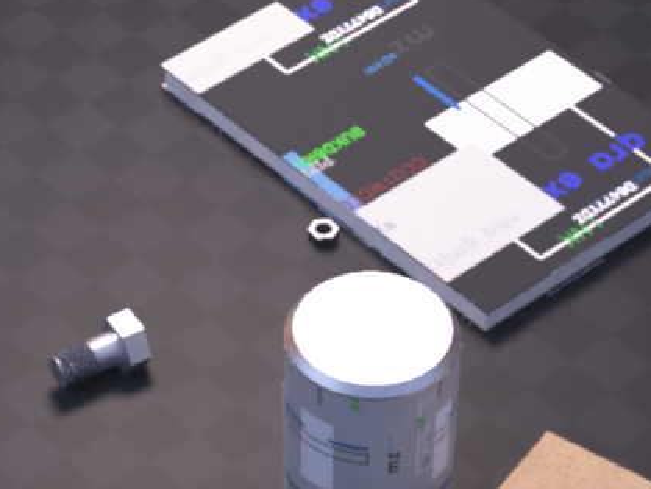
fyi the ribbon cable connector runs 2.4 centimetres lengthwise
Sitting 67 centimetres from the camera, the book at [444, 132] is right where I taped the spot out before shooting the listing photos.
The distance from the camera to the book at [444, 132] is 67 centimetres.
